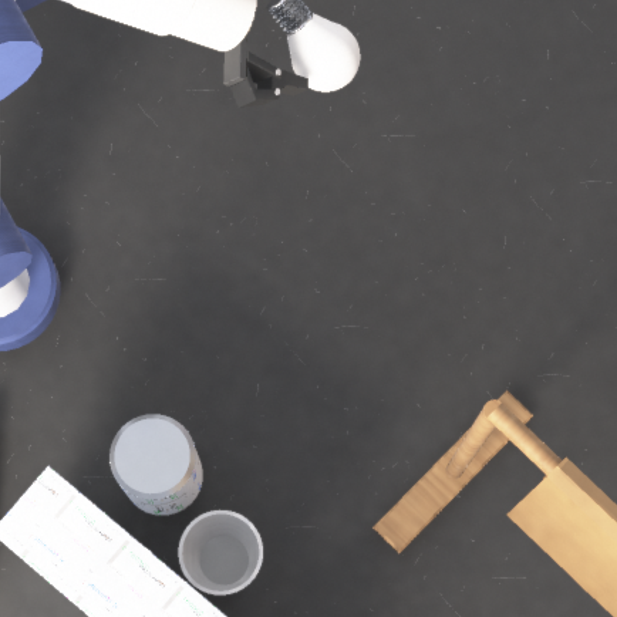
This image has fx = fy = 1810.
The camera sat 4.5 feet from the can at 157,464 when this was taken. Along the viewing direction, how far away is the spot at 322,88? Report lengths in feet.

4.4

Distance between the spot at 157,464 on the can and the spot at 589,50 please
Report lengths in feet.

1.8

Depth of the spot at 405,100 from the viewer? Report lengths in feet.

5.1

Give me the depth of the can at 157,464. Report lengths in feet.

4.5

